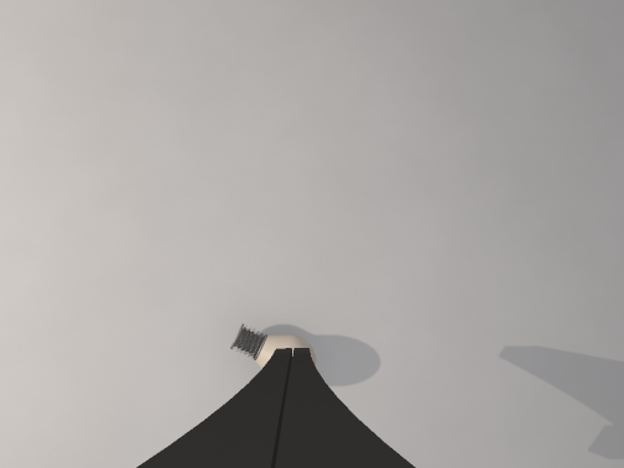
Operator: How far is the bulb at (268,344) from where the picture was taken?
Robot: 0.18 m
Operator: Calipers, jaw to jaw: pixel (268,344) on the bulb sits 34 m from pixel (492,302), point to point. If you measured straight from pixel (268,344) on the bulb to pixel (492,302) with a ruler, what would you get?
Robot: 34 m can't be right. It looks like about 0.141 m.
